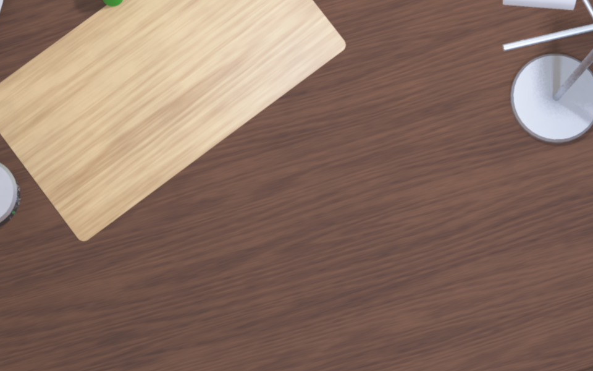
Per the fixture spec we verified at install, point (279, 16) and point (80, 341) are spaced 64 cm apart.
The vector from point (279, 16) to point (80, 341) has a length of 64 cm.
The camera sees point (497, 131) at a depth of 282 cm.
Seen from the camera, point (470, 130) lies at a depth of 282 cm.
